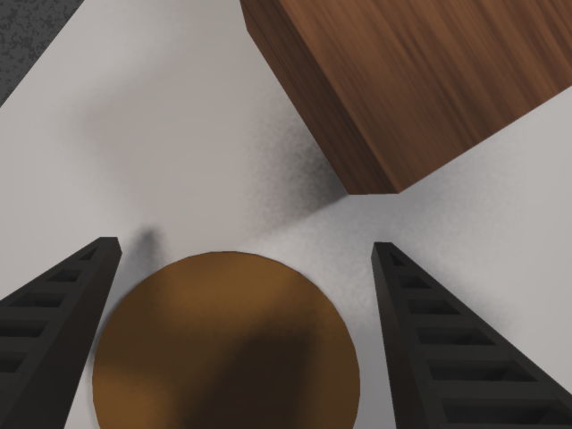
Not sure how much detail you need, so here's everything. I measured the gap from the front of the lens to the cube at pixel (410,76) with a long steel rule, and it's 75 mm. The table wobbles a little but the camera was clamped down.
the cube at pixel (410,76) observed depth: 75 mm
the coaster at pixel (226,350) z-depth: 135 mm
